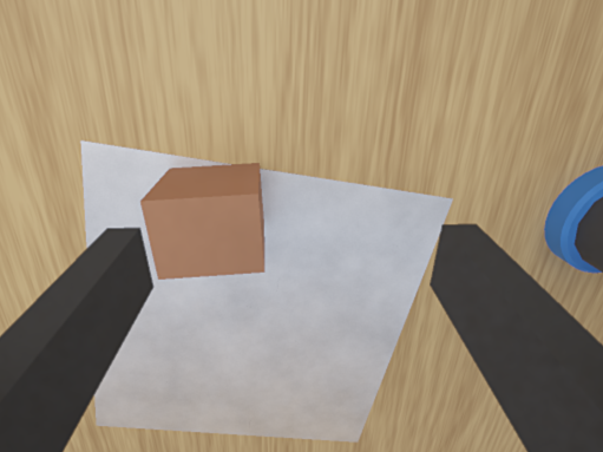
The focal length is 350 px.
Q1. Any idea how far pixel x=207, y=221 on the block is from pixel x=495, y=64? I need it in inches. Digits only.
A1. 8.6

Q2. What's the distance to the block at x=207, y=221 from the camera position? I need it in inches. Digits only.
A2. 7.9

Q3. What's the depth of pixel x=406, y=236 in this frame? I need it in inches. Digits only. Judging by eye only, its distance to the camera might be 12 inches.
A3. 11.6

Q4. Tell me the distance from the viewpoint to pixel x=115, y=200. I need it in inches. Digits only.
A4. 10.1

